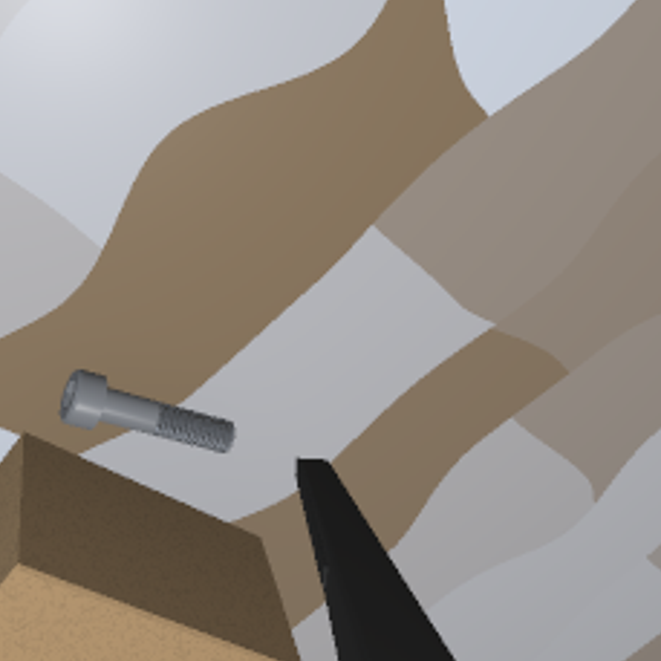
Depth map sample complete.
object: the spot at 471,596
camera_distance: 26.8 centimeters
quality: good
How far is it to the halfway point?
13.4 centimeters.
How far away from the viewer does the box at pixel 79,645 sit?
16.2 centimeters.
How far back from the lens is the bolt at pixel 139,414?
17.1 centimeters.
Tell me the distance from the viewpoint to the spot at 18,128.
13.2 centimeters.
